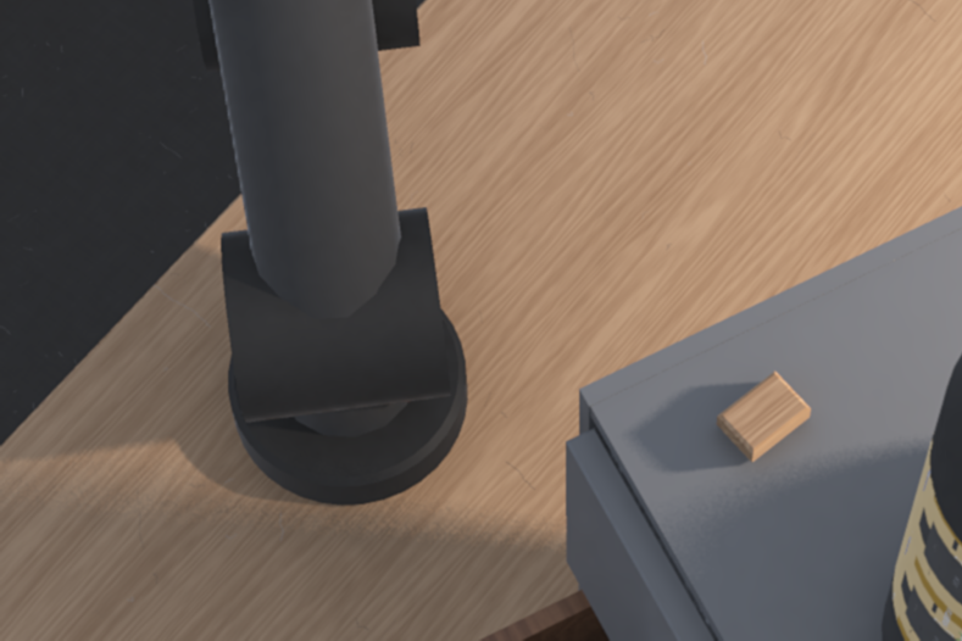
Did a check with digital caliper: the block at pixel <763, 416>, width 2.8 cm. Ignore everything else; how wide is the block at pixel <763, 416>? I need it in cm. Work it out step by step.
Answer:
Real size = 2.8 cm (your figure)
So the width is 2.8 cm.
